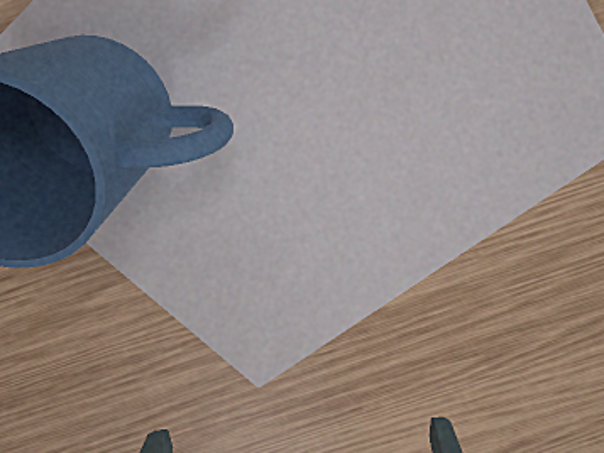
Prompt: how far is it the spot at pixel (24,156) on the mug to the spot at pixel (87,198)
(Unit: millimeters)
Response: Around 35 mm.

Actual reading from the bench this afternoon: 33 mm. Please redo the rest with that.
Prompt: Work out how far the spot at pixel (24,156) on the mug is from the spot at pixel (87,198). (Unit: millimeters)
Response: The stated value is 33 mm.

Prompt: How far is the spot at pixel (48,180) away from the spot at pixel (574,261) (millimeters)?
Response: I get 268 mm.

